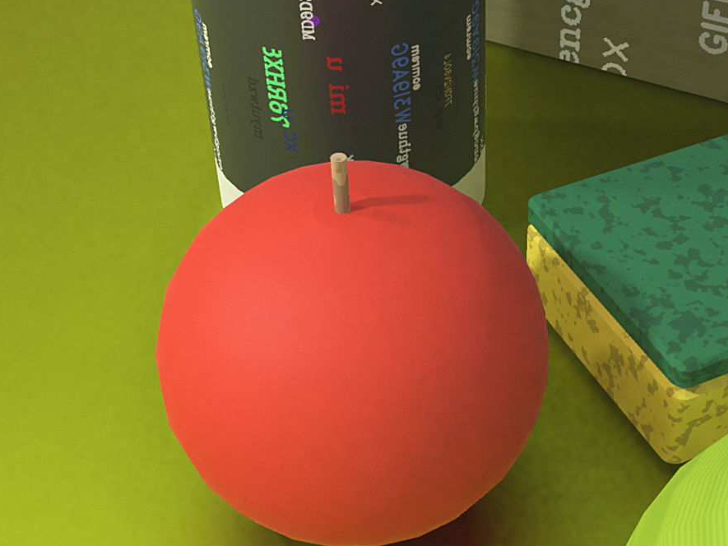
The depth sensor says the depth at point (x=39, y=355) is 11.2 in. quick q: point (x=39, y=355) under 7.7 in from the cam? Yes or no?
no
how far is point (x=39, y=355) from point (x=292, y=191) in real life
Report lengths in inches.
3.4 in
